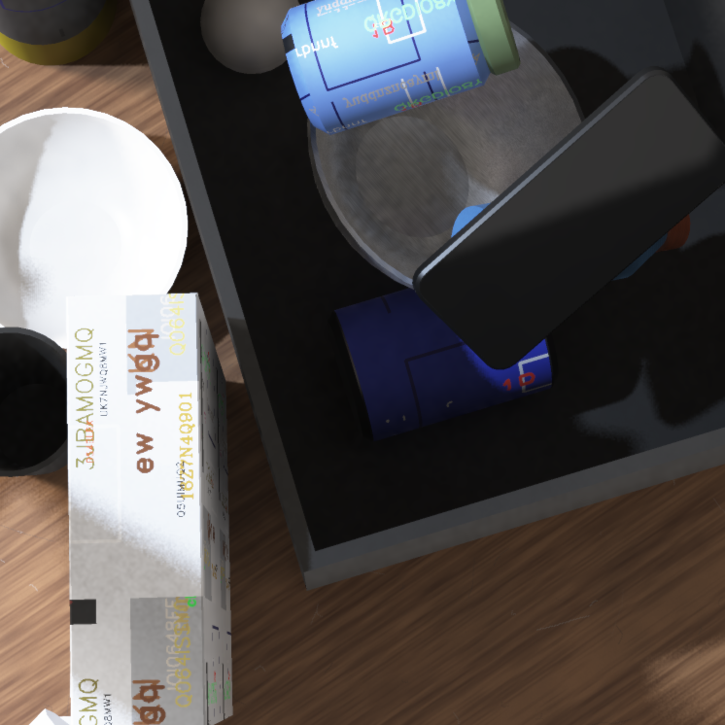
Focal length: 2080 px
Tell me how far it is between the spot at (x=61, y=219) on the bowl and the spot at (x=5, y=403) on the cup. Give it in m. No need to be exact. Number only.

0.11

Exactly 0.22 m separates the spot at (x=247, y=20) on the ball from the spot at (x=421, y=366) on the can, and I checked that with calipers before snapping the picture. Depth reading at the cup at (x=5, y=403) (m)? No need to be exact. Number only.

1.19

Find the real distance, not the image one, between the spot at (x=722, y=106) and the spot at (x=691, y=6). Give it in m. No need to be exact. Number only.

0.06

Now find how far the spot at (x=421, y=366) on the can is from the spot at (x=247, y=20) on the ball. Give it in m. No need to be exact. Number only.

0.22

